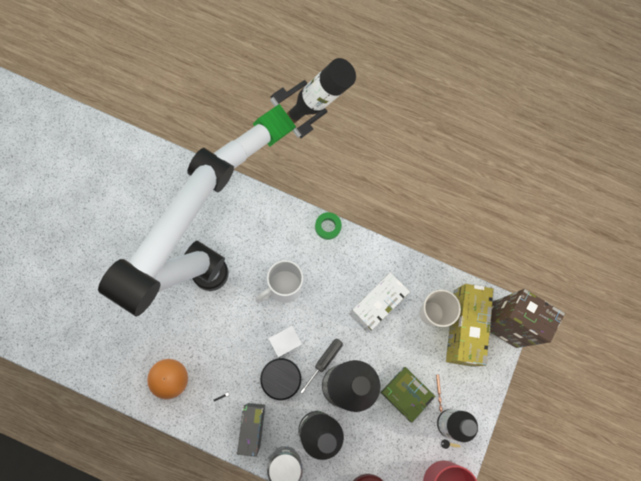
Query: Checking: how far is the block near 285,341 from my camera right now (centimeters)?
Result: about 125 centimeters
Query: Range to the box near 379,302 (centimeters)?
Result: about 123.9 centimeters
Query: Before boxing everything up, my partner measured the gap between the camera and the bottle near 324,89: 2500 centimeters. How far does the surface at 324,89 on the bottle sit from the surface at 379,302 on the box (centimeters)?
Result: about 44.5 centimeters
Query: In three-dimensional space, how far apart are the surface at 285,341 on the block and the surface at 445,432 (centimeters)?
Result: about 37.1 centimeters
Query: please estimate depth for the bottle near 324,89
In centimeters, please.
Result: That 2500 centimeters doesn't fit this picture. I'd estimate 117.1 centimeters.
